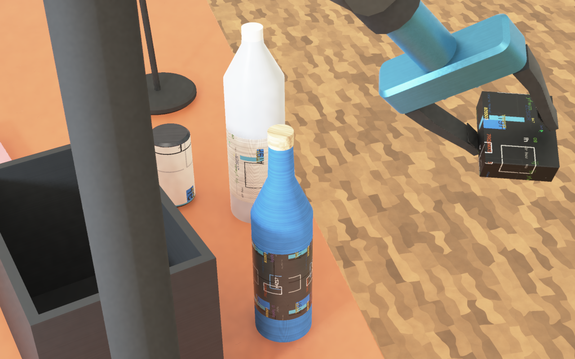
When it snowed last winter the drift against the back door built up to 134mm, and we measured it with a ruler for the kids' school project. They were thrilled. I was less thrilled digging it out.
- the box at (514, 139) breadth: 79mm
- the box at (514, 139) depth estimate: 842mm
